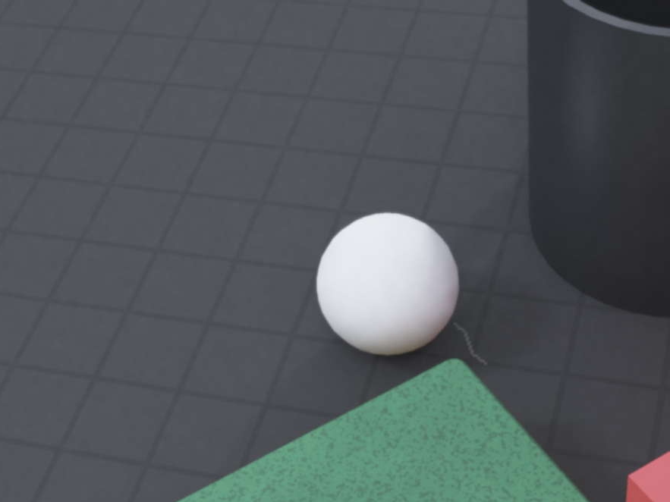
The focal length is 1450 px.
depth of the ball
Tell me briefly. Approximately 38.8 cm.
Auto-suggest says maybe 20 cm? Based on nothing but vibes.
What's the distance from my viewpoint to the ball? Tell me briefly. Maybe 38.8 cm.
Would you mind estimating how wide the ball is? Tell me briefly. 3.9 cm wide.
